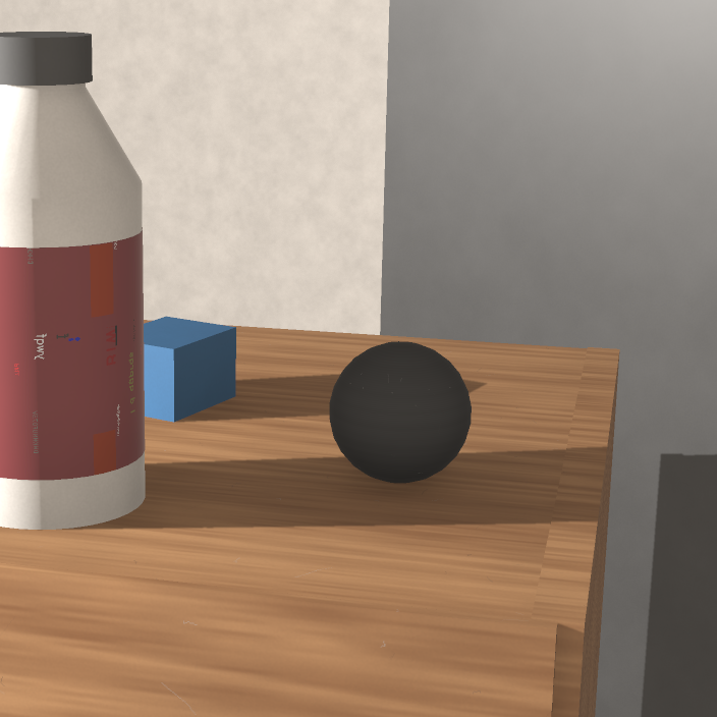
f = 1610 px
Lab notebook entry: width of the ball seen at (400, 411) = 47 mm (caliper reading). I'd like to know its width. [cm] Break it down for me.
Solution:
True span ~ 4.7 cm (given)
So the width is 4.7 cm.
